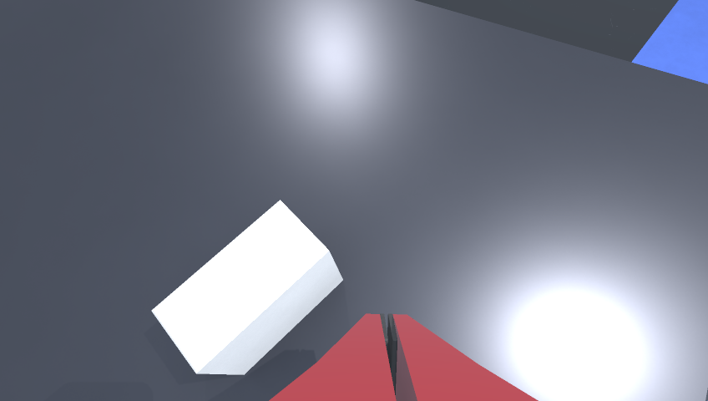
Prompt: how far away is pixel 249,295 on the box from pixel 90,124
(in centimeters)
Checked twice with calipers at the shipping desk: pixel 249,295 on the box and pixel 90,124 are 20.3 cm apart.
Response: 20.3 cm.

